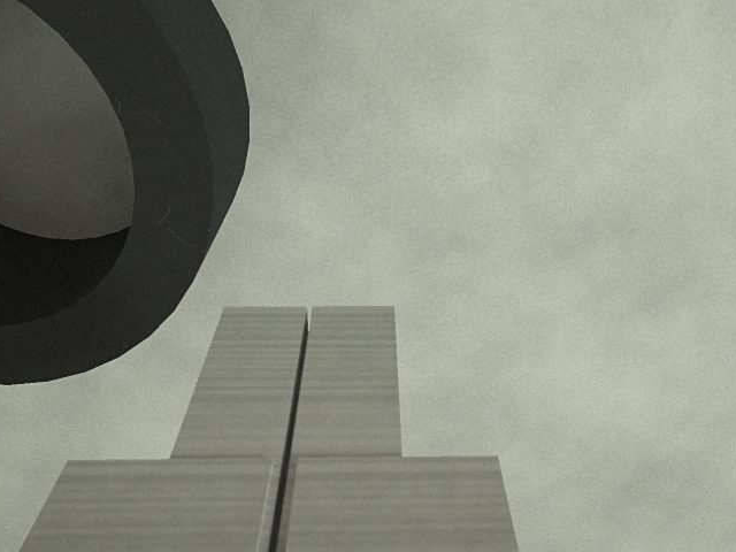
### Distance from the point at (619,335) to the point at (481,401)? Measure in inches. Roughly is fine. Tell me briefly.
Around 2 inches, point to point.

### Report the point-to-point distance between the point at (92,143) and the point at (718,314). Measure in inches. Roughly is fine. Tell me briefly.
Somewhere around 8 inches.

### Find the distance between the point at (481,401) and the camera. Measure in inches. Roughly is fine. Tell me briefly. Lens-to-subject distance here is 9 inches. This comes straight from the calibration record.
9 inches.

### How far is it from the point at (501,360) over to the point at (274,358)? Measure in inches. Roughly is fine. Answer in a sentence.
It comes to 5 inches.

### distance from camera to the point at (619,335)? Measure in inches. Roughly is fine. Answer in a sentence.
That's 9 inches.

